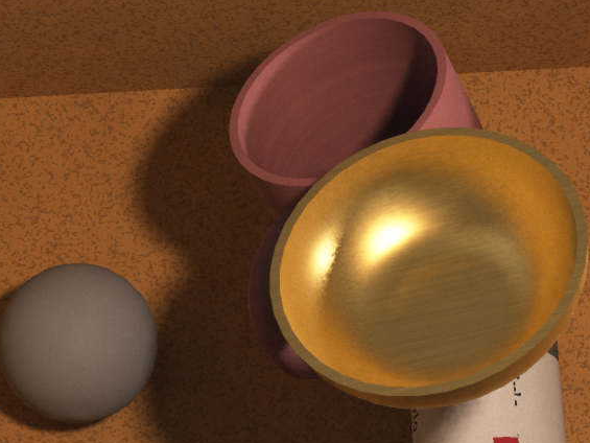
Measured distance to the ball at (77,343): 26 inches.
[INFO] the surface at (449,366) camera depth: 22 inches
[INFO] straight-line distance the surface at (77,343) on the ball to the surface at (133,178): 4 inches
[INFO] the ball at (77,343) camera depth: 26 inches
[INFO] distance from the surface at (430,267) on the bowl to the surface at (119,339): 5 inches
